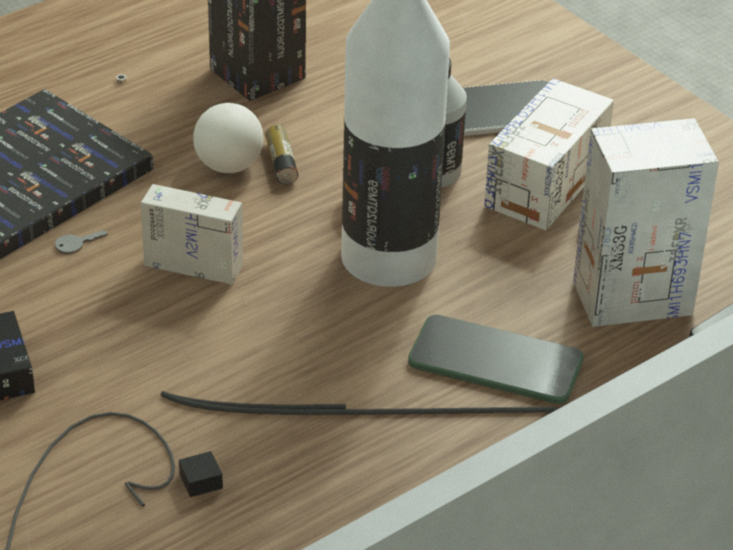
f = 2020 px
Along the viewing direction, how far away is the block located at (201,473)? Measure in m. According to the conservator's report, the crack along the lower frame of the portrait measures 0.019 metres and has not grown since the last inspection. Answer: 1.61 metres
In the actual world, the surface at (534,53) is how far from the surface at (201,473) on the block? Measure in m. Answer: 0.709 metres
